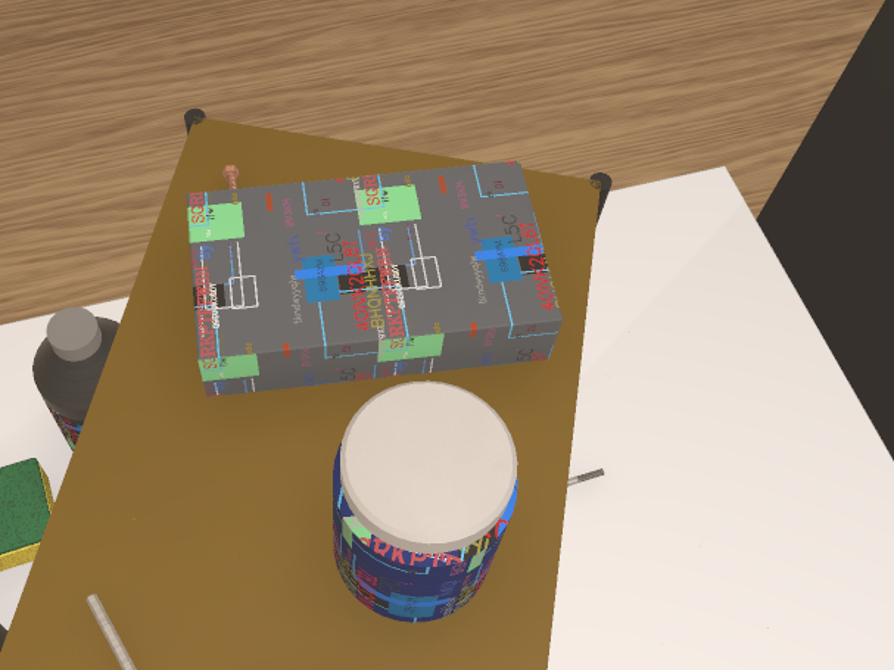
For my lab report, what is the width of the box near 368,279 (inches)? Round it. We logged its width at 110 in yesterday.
About 4 in, going by the photo. Is 110 in a typo?
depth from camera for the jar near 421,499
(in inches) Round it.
~15 in
